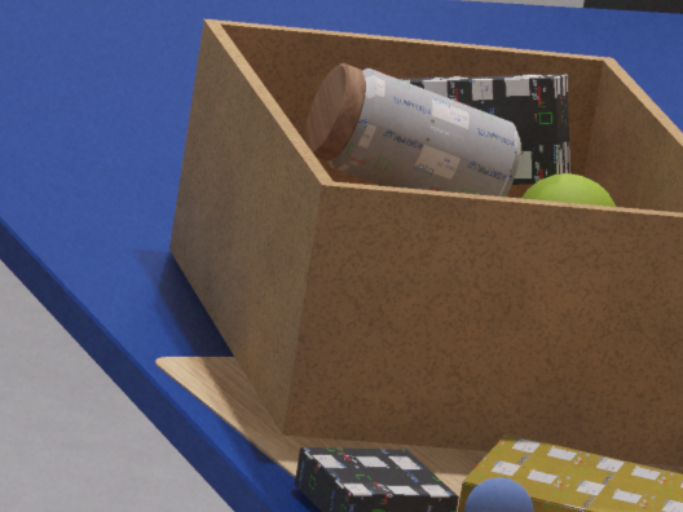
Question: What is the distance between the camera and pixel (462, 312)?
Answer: approximately 3.9 meters

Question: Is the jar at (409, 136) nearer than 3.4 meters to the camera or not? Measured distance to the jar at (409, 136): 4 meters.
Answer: no

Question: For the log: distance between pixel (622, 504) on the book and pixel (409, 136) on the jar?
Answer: approximately 0.4 meters

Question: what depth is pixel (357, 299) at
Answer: approximately 3.9 meters

